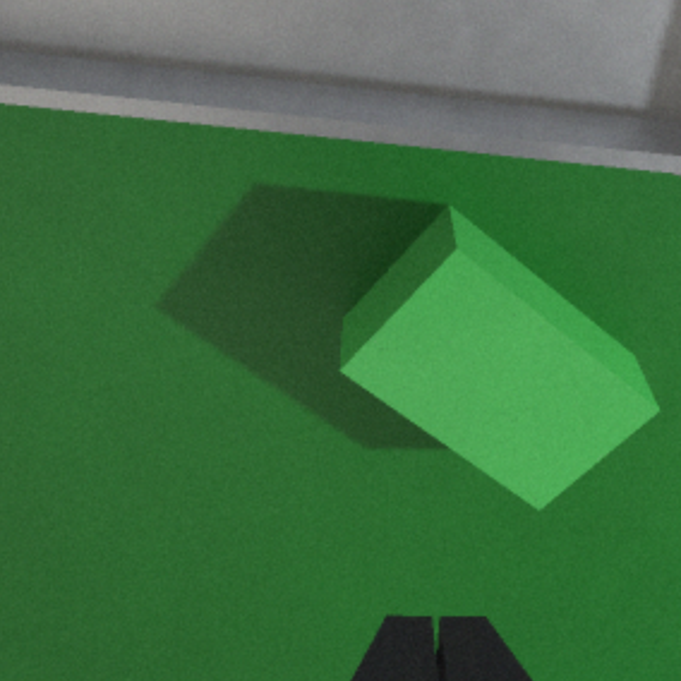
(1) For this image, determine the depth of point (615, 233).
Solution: 16.3 cm.
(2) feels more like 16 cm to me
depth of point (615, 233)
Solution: 16.3 cm.
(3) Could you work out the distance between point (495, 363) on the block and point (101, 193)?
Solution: 7.5 cm.
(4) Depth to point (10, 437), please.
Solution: 19.1 cm.
